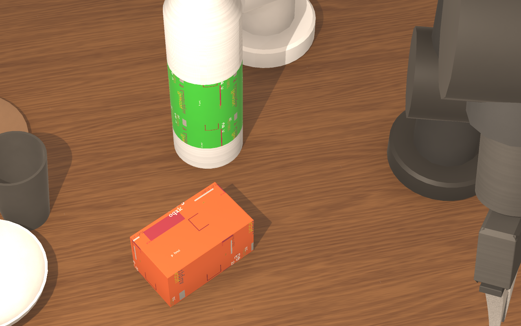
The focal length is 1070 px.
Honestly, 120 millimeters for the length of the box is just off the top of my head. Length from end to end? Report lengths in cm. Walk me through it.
Depth ≈ 122.2 cm
Edge pixels: (143, 277), (242, 208)
Size in the image = √((242 − 143)² + (277 − 208)²) = 121 px
True size = depth × size in the image / focal length = 122.2 × 121 / 1070 = 13.8 cm
